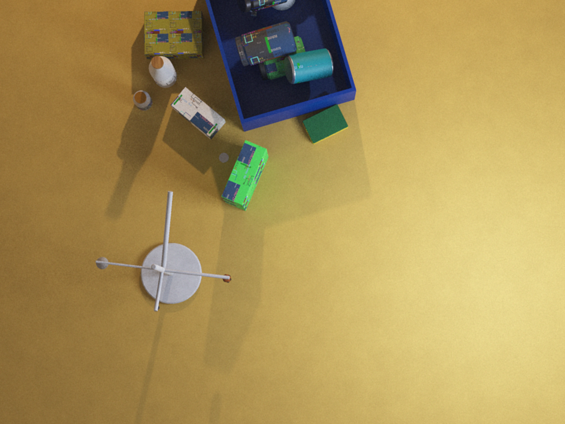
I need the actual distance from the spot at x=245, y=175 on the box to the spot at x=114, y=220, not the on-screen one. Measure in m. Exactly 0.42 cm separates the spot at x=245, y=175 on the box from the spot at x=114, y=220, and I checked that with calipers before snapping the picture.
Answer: That 0.42 cm doesn't fit this picture. I'd estimate 0.42 m.
